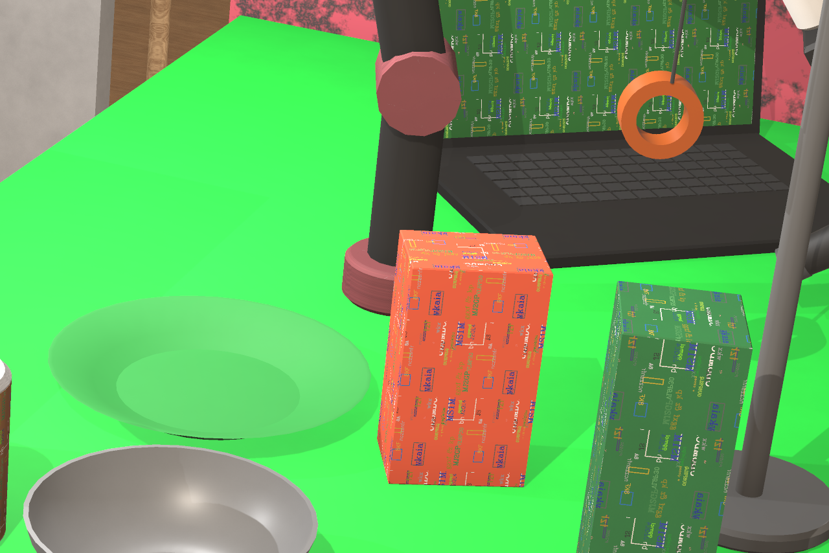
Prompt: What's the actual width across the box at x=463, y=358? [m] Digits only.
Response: 0.1

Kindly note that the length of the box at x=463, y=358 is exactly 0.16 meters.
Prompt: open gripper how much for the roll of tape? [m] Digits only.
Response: 0.05

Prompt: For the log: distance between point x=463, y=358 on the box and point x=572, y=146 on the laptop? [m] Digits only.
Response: 0.63

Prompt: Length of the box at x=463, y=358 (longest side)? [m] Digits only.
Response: 0.16

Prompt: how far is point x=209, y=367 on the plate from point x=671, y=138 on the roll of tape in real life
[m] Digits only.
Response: 0.38

